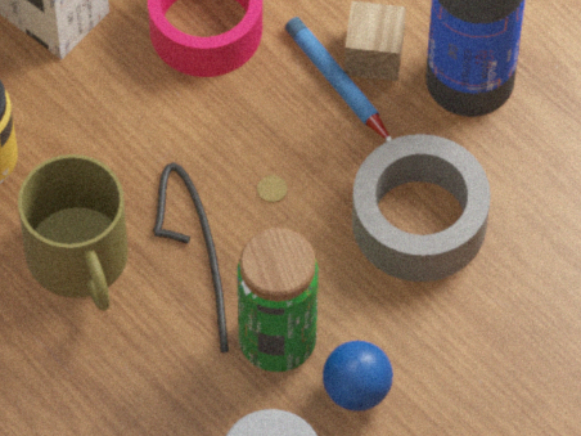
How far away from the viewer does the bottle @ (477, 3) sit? 2.62m
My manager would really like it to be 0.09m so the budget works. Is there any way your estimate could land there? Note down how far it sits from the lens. 2.62m
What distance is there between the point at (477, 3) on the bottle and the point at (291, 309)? 0.29m
